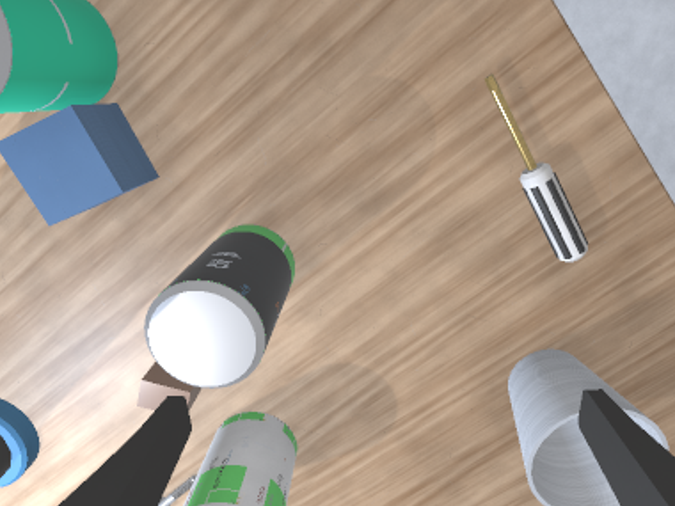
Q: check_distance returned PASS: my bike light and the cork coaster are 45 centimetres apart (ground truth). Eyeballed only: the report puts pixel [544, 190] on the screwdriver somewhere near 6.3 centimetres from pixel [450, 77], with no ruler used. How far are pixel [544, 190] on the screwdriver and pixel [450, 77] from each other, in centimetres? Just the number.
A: 10
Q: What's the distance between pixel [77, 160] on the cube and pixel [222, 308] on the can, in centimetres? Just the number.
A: 13.8
